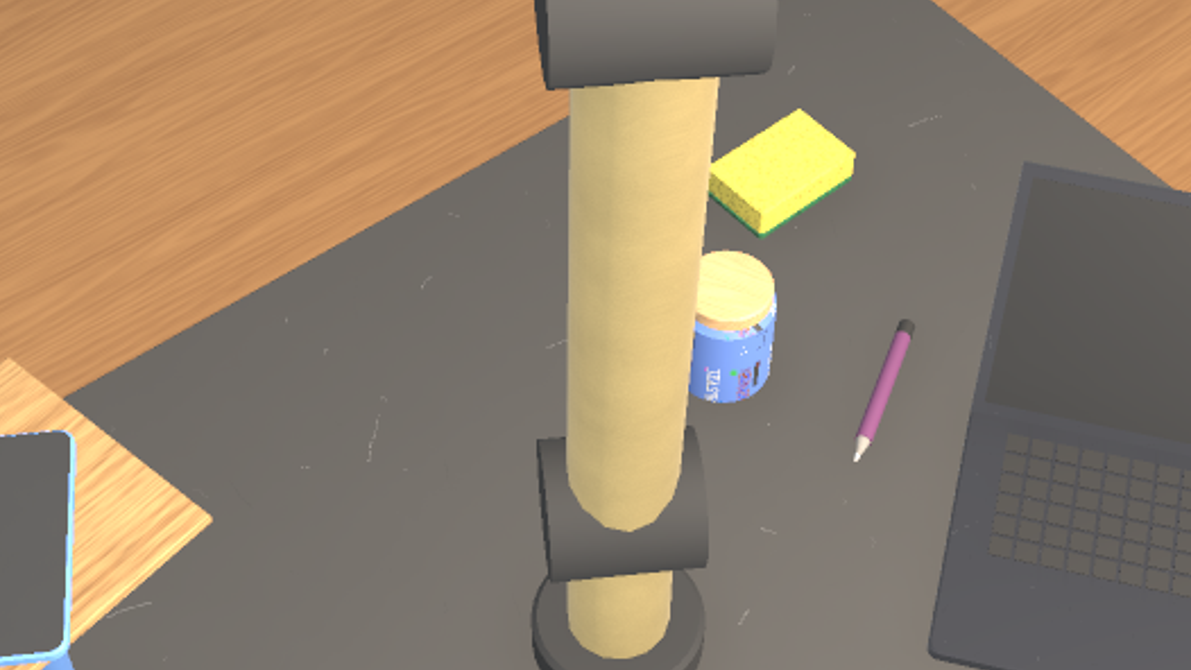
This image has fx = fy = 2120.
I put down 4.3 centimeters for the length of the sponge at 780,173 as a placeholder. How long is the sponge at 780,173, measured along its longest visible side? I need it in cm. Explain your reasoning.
Depth ≈ 175.5 cm
Opposite edges: (724, 209), (834, 137)
Size in the image = sqrt((834 - 724)^2 + (209 - 137)^2) = 131 px
True size = depth * size in the image / focal length = 175.5 * 131 / 2120 = 10.8 cm
